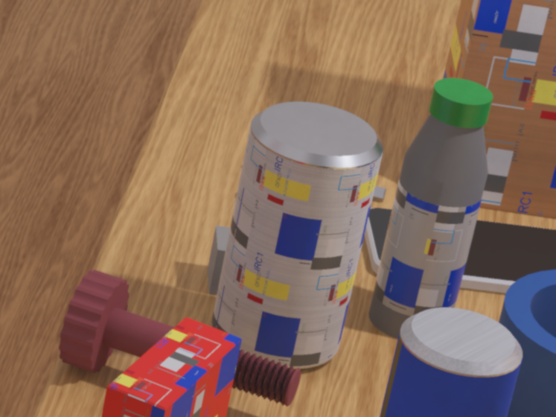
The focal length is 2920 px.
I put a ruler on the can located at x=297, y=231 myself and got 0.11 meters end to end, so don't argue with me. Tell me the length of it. 0.11 meters
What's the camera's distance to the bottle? 1.26 meters
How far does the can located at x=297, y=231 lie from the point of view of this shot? 1.22 meters
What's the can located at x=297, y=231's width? 0.06 meters
